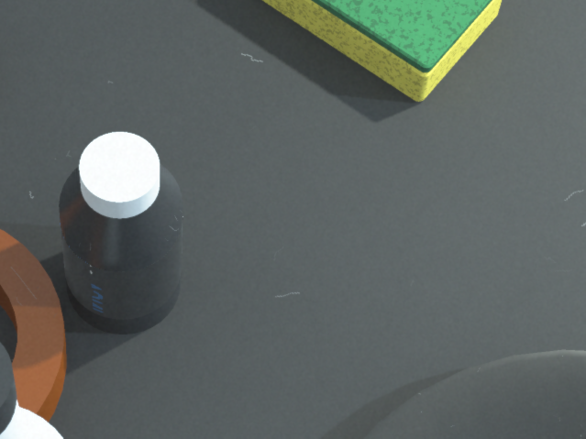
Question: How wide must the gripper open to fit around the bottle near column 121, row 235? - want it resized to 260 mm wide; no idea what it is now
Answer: About 46 mm

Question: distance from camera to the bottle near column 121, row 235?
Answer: About 695 mm

